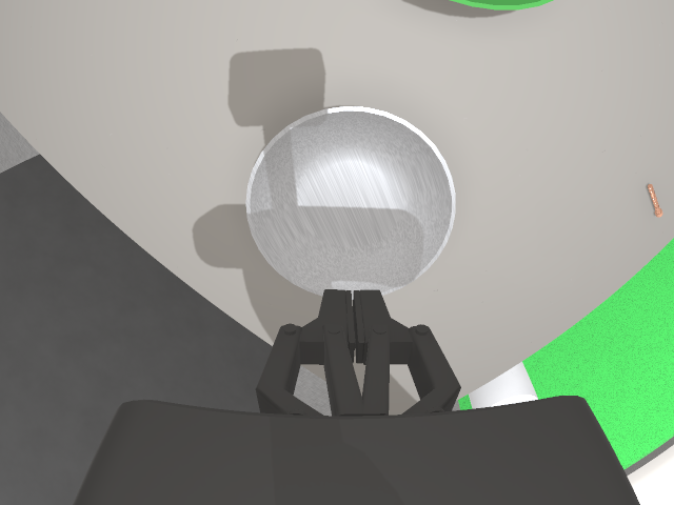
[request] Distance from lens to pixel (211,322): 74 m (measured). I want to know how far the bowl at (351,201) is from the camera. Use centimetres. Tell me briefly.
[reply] The bowl at (351,201) sits about 26.3 cm away.
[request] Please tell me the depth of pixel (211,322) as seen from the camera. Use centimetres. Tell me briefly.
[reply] It looks closer to 74.4 cm, so I'd double-check that 74 m.
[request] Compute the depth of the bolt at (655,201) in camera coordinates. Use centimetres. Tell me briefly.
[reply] It's about 24 cm away.
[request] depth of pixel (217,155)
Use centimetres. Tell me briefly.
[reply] Roughly 25 cm from the viewpoint.
